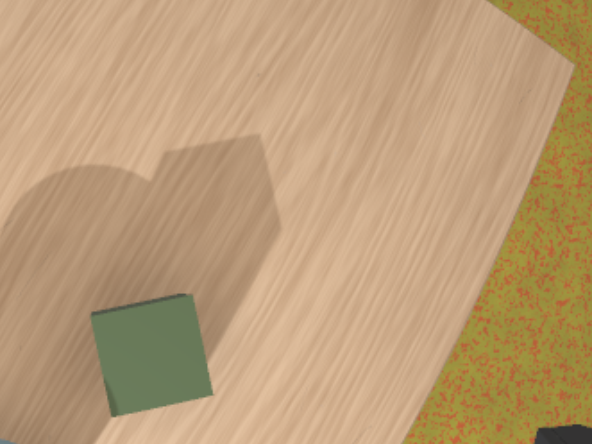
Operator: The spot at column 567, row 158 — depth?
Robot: roughly 1384 millimeters
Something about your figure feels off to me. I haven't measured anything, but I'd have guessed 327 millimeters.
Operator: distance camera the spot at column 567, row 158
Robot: roughly 1384 millimeters
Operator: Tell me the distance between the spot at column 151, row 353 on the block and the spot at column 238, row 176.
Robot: roughly 105 millimeters
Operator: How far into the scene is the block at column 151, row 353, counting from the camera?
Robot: roughly 301 millimeters
